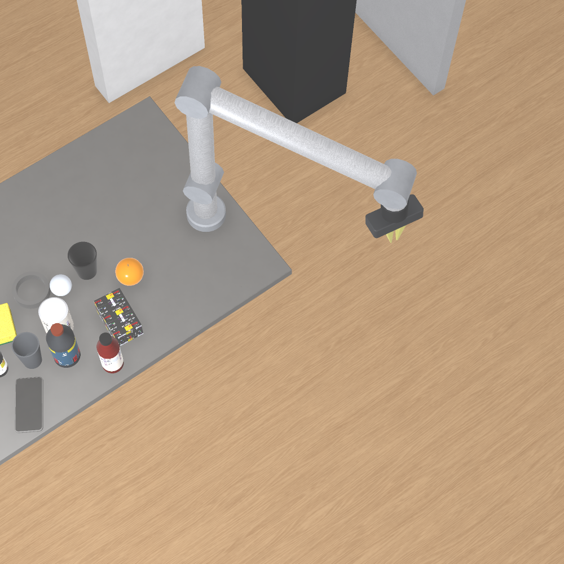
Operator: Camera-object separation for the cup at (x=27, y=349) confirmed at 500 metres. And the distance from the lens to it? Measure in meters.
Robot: It looks closer to 3.01 metres, so I'd double-check that 500 metres.
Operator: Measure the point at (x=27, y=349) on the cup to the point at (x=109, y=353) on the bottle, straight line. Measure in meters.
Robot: 0.25 metres
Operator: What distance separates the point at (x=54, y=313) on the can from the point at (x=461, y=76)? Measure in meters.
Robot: 2.13 metres
